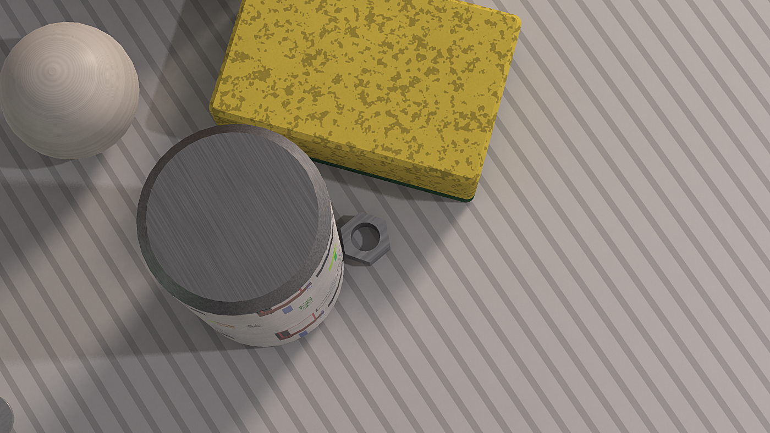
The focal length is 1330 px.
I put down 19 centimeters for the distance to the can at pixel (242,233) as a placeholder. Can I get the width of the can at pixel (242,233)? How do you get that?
Distance from the camera ~ 44.9 cm
Endpoints: (187, 307), (308, 156)
Size in pixels = sqrt((308 - 187)**2 + (307 - 156)**2) = 193 px
Physical size = distance from the camera * size in pixels / focal length = 44.9 * 193 / 1330 = 6.5 cm
